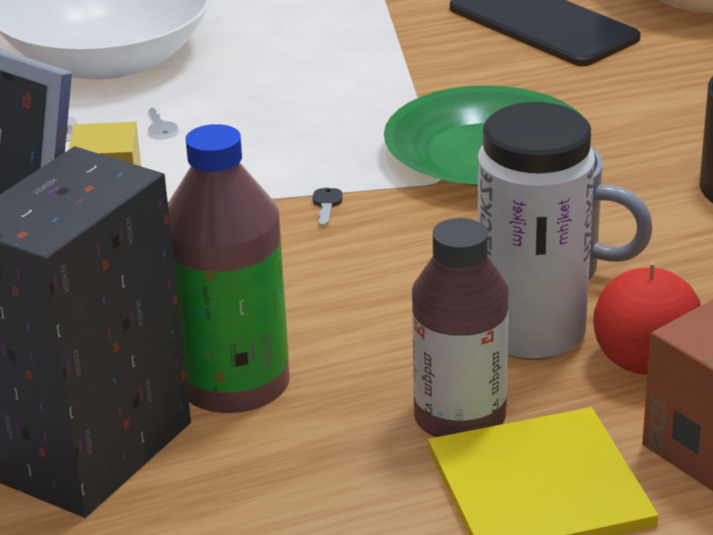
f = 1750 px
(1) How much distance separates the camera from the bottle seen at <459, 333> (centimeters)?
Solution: Around 94.8cm.
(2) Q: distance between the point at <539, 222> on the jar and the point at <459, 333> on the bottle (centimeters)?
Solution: Straight line: 8.9cm.
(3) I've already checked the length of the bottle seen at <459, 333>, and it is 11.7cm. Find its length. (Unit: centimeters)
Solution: Based on your figure, 11.7cm.
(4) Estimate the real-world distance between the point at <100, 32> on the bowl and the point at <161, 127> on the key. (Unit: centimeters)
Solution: I get 16.8cm.
